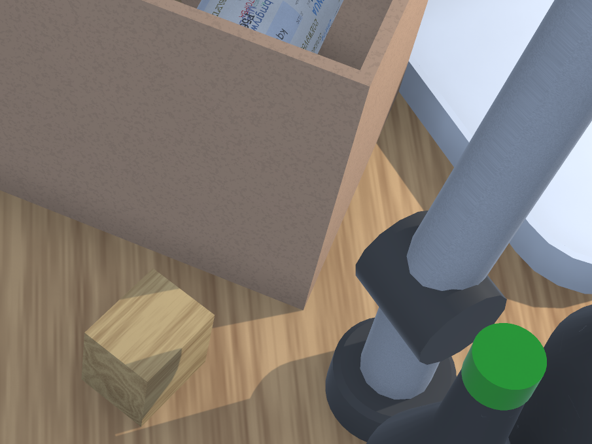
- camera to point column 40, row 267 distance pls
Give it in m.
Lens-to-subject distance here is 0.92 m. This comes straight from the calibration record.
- Based on your figure, 0.92 m.
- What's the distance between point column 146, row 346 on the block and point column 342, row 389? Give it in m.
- Straight line: 0.119 m.
